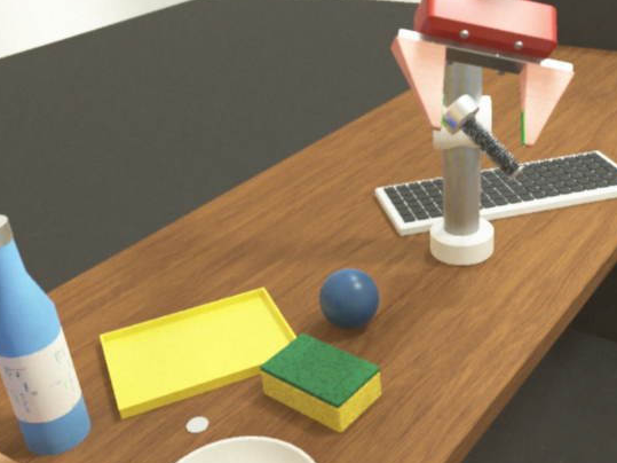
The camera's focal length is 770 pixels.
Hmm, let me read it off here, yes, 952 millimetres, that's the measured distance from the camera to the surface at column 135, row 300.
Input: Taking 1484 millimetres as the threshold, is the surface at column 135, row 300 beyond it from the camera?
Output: no
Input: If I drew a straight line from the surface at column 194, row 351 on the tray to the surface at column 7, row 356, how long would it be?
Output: It comes to 217 millimetres.
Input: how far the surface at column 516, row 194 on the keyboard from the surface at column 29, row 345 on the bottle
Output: Straight line: 680 millimetres.
